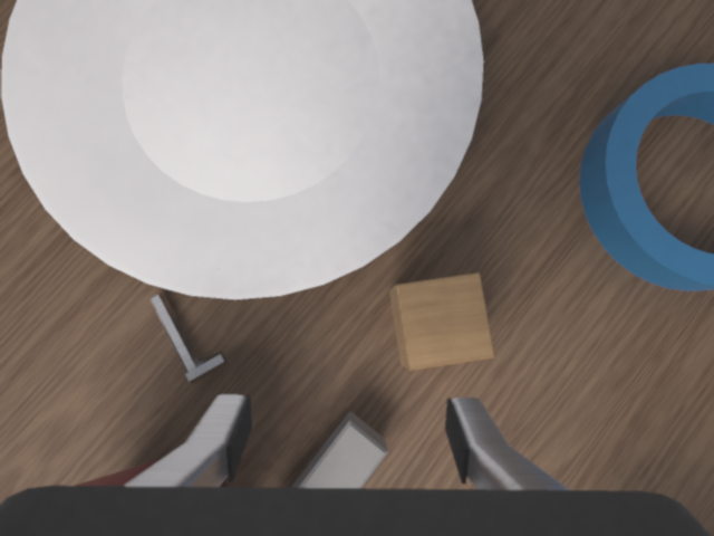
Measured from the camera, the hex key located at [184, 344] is 21 centimetres away.
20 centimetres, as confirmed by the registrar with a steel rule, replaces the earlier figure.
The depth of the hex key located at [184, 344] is 20 centimetres.
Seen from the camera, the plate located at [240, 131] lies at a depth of 21 centimetres.
